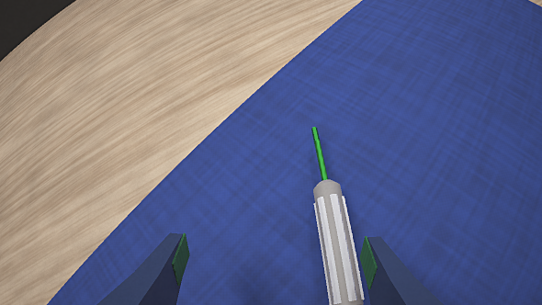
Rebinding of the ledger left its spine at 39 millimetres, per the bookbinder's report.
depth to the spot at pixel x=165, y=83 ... 247 millimetres
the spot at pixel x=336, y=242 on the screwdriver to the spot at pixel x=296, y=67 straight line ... 136 millimetres
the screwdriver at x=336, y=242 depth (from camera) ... 132 millimetres
